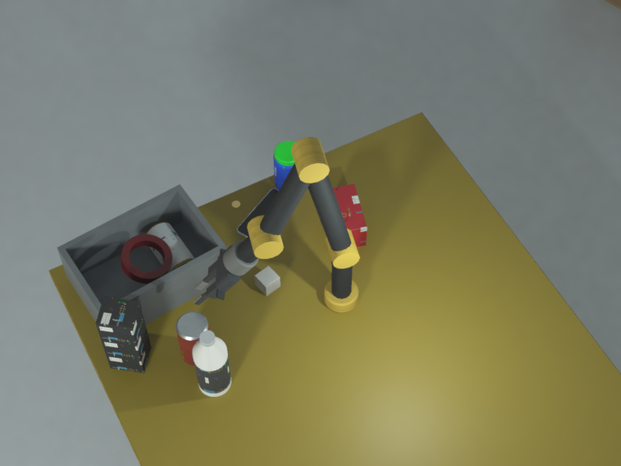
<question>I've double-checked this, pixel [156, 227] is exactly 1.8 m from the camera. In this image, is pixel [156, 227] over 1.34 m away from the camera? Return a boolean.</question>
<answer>true</answer>
